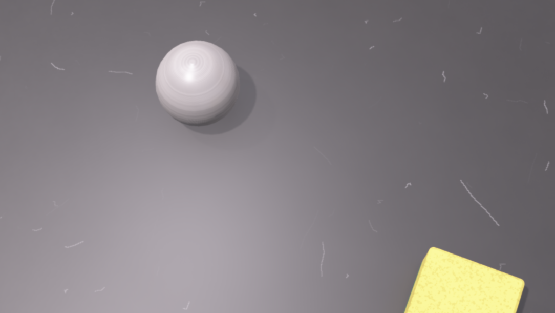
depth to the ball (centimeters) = 53.9
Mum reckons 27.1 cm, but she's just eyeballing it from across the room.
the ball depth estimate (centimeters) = 53.9
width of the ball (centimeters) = 6.5
